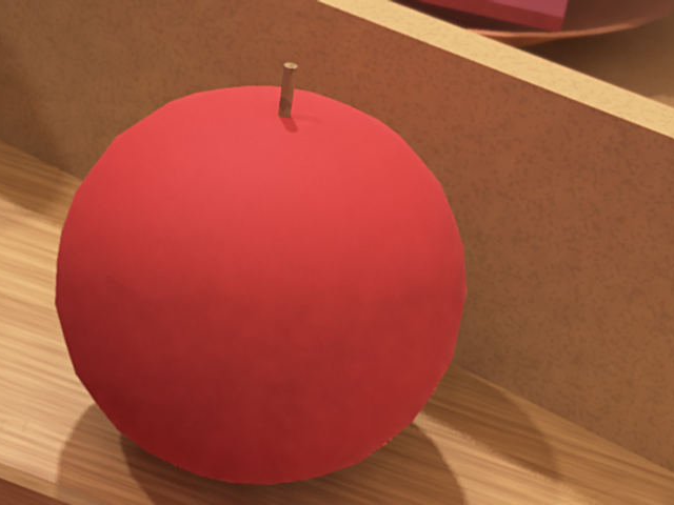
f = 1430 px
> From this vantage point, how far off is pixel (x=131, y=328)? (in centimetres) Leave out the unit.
25.6
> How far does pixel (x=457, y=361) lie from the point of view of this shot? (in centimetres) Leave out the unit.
34
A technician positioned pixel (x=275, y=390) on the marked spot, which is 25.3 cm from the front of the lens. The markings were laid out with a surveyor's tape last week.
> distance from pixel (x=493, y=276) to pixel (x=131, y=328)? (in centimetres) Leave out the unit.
10
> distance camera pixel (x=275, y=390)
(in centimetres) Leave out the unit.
25.3
